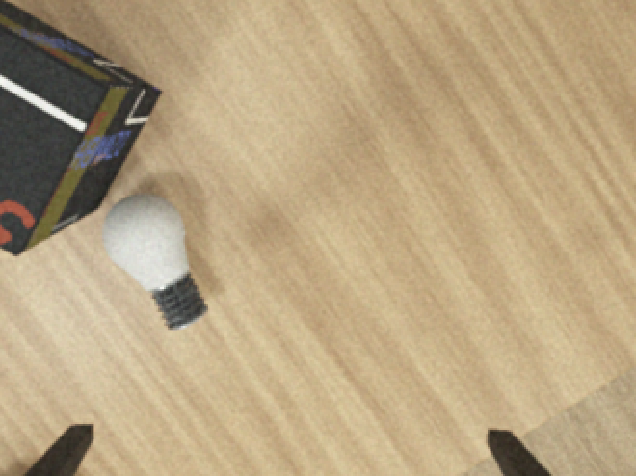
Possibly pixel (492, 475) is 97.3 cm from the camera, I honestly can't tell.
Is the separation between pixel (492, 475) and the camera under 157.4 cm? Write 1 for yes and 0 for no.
1

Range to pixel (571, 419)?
126.6 cm.

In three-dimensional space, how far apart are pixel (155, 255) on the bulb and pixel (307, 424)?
9.4 cm.

